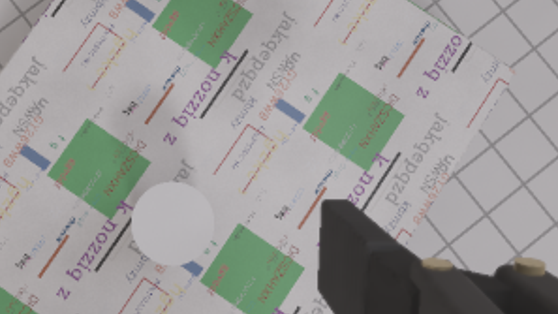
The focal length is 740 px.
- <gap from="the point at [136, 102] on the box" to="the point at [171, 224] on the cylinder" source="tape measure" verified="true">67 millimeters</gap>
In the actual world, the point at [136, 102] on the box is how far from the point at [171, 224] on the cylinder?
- 67 millimeters
